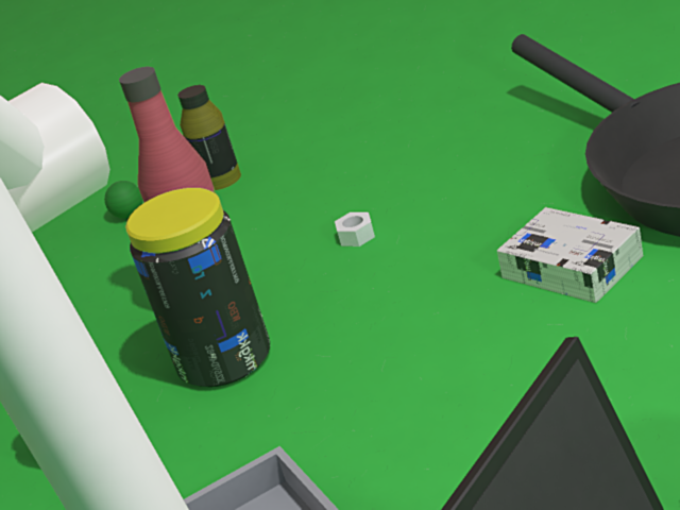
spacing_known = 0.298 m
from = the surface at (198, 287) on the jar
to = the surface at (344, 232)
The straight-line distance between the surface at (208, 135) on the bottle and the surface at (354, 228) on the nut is 0.304 m.
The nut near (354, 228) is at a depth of 1.547 m.
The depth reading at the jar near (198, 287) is 1.3 m.
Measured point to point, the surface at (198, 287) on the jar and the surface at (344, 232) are 0.298 m apart.
